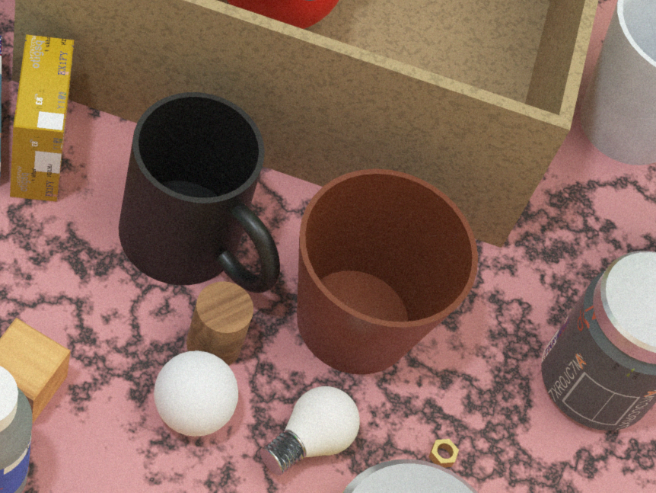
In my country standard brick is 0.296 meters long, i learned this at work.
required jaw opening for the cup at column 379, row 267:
0.105 meters.
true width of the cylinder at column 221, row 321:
0.028 meters.
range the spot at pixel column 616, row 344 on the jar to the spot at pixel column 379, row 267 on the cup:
0.143 meters.
